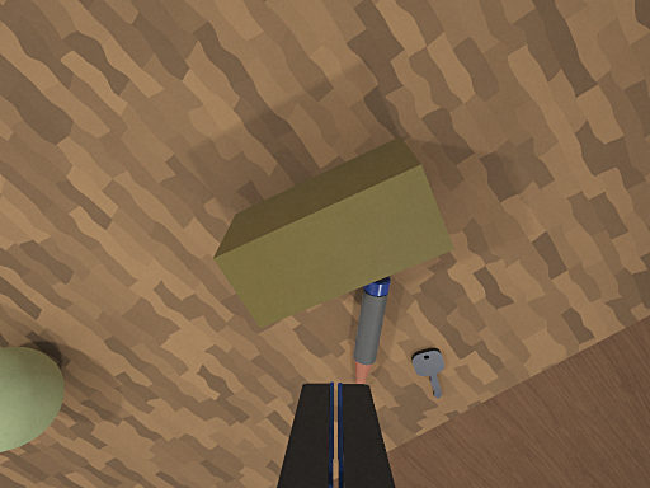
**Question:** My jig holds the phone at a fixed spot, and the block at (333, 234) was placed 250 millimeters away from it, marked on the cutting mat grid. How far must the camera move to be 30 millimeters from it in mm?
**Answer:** Going by the figure you gave, it's 220 millimeters.

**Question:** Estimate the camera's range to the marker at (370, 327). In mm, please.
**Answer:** 344 millimeters.

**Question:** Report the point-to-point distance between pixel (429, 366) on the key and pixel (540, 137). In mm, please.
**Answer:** Straight line: 211 millimeters.

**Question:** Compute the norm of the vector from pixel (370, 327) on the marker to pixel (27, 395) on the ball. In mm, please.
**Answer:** Straight line: 272 millimeters.

